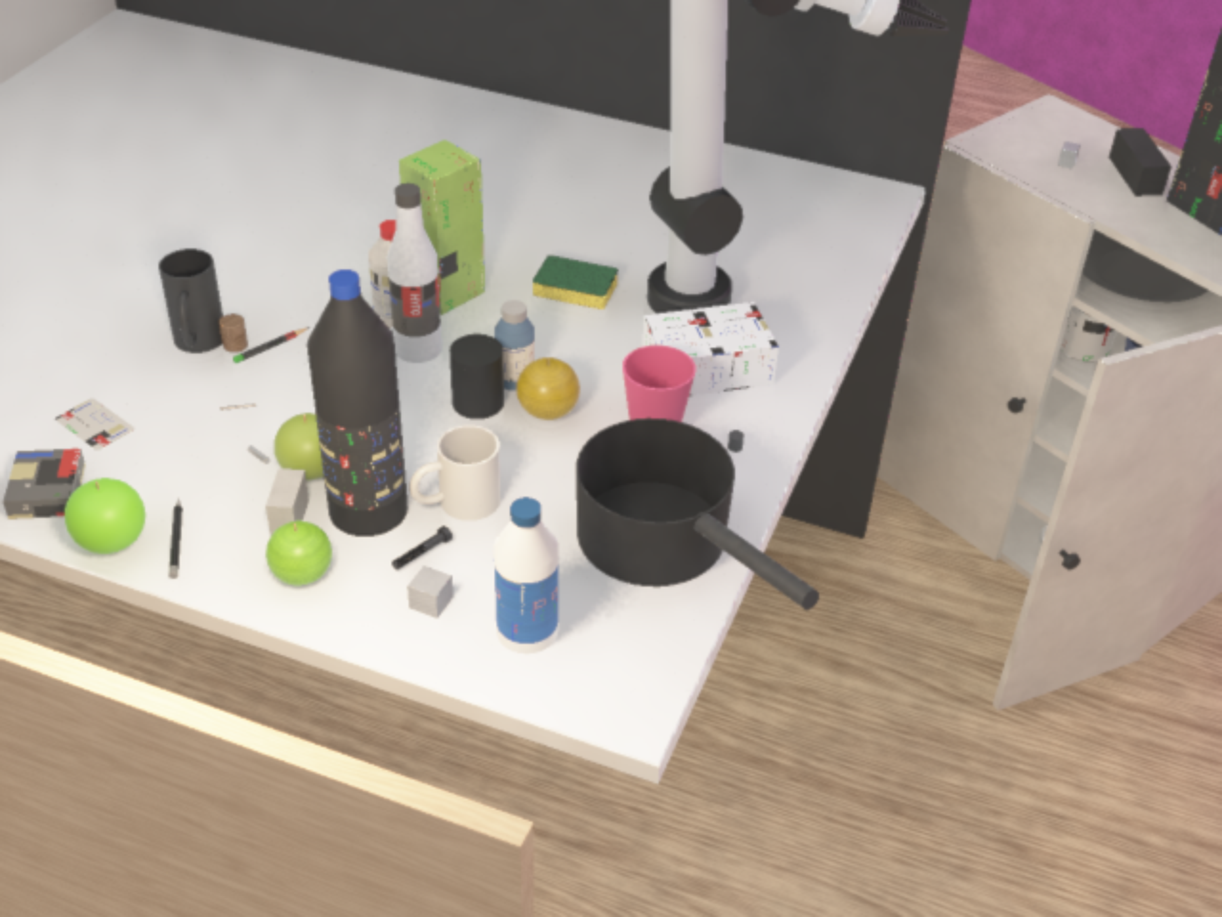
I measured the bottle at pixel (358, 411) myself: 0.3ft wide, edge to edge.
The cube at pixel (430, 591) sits 5.5ft from the camera.
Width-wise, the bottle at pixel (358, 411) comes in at 0.3ft.
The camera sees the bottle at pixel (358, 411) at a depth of 5.5ft.
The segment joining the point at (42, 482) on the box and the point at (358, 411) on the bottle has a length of 1.4ft.
